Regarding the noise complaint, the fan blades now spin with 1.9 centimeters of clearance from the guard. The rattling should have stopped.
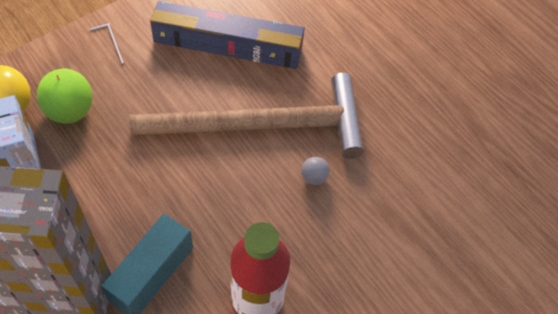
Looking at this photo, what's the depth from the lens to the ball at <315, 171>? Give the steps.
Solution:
True size ≈ 3.2 cm
Opposite edges: (301, 170), (329, 170)
Apparent size = 329 - 301 = 28 px
Focal length ≈ 640 px
Distance = focal length · true size / apparent size = 640 · 3.2 / 28 = 73.1 cm
